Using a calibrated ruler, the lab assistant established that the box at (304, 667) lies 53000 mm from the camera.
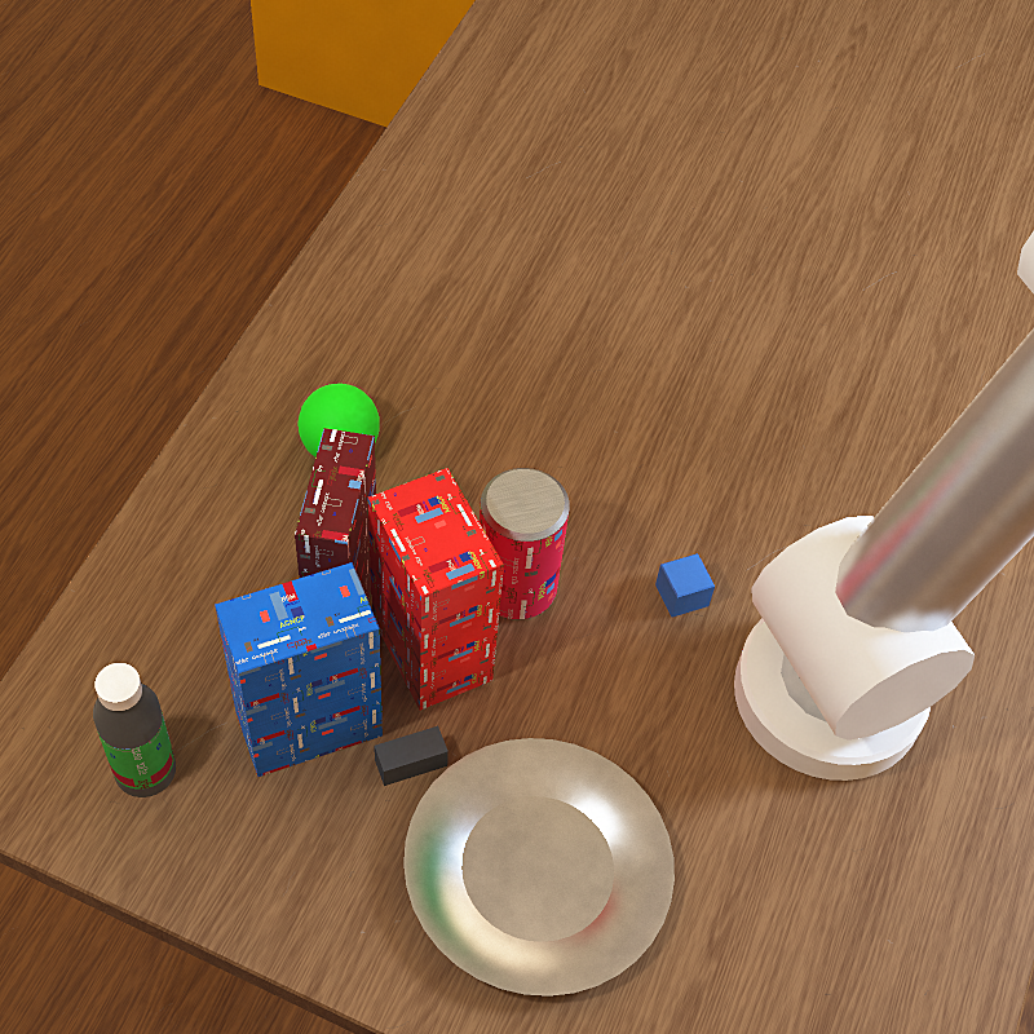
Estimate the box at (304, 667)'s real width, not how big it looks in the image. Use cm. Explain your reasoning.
53000 mm can't be right, so I'll go by the picture.
Depth ≈ 106.7 cm
Edges: (232, 691), (379, 646)
Span in pixels = √((379 - 232)² + (691 - 646)²) = 154 px
Focal length ≈ 1580 px
Actual span = depth · span in pixels / focal length = 106.7 · 154 / 1580 = 10.4 cm
